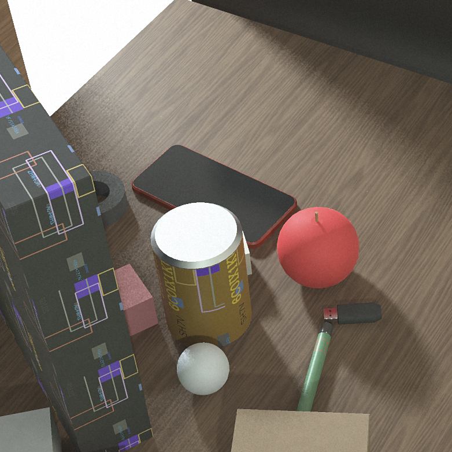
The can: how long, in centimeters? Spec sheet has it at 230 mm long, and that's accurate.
23 cm.
